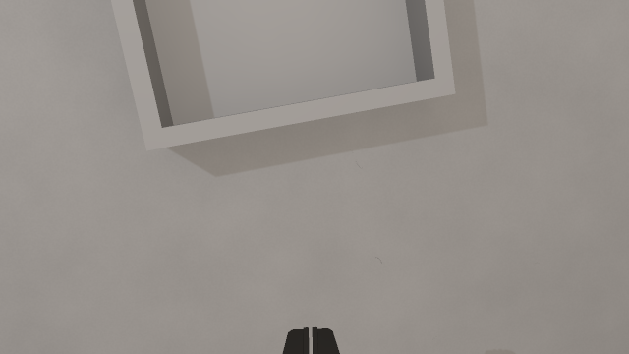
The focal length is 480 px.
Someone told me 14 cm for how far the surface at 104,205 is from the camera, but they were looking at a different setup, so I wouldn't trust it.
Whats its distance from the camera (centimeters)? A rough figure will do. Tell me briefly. Depth: 19 cm.
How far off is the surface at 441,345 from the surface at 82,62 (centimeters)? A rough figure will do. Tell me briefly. About 19 cm, straight-line.
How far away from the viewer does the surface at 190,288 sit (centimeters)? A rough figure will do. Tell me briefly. Its depth is about 19 cm.
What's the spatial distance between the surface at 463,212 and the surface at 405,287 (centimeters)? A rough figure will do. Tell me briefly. roughly 4 cm
